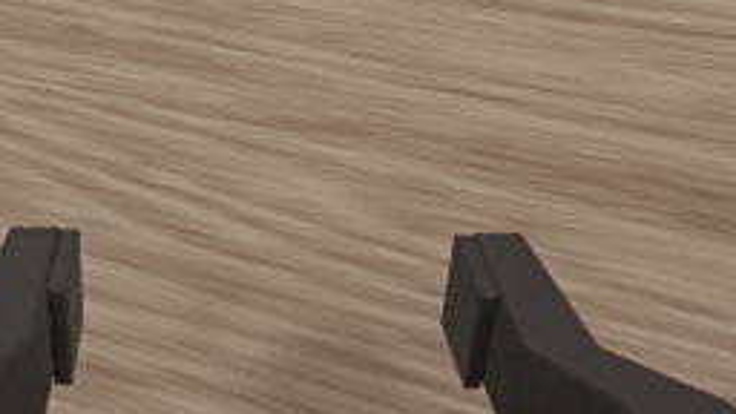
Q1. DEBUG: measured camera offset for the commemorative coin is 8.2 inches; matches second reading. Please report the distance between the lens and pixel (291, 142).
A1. 7.2 inches

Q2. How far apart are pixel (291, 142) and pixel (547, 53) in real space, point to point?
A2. 2 inches

